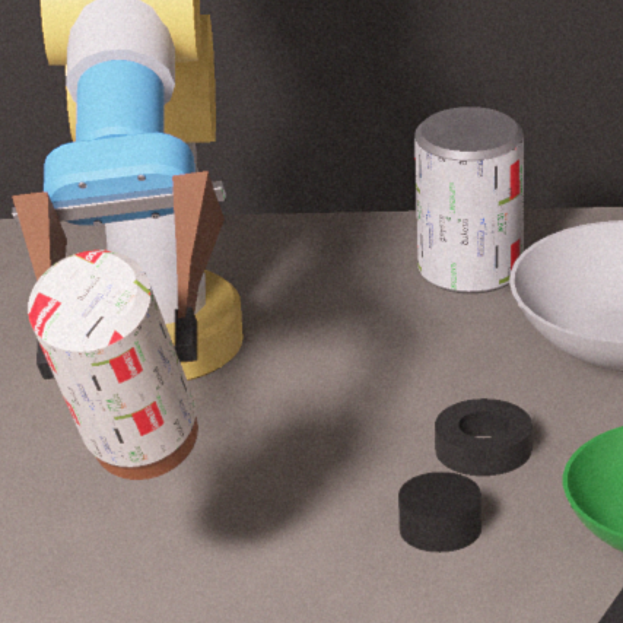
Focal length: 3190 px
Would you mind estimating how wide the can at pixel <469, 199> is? About 0.07 metres.
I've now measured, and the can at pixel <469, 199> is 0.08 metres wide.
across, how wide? You said it's 0.08 metres.
